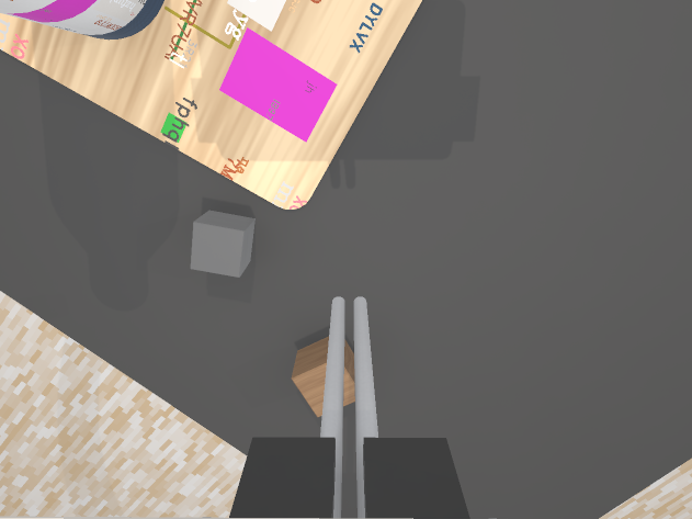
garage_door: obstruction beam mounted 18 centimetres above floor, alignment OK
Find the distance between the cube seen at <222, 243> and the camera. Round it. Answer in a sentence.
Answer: Relative to the camera, the cube seen at <222, 243> sits at a depth of 21 centimetres.
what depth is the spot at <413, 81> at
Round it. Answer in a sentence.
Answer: The spot at <413, 81> is at a depth of 21 centimetres.
